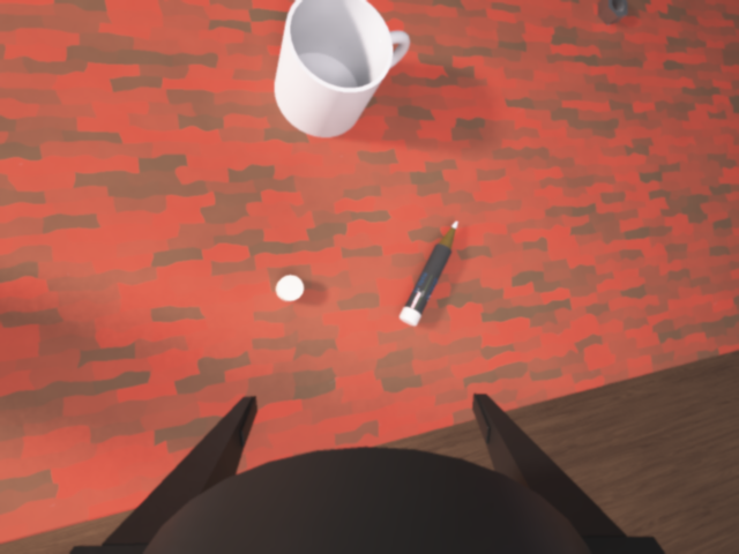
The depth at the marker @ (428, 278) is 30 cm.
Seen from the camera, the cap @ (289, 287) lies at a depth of 26.9 cm.
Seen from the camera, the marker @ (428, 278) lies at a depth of 30 cm.
